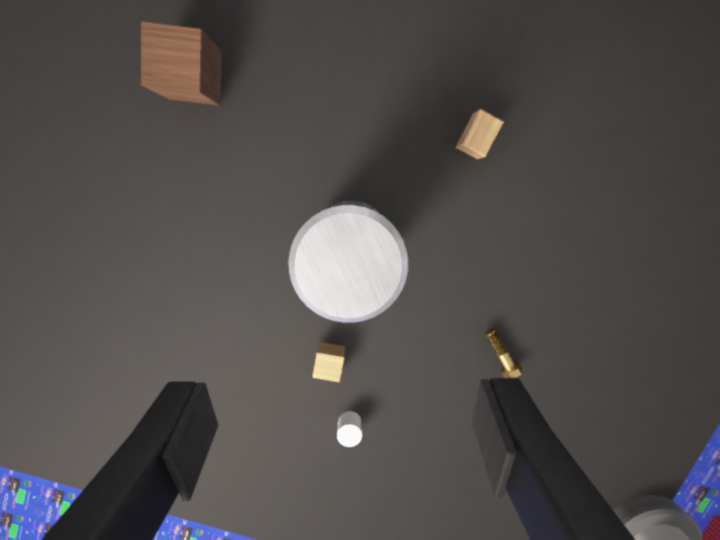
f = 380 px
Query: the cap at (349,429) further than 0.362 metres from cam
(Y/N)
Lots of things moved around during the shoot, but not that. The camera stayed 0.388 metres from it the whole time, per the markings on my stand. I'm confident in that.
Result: Y
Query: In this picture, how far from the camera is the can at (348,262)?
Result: 0.235 metres
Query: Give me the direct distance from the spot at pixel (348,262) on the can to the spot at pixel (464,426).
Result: 0.283 metres
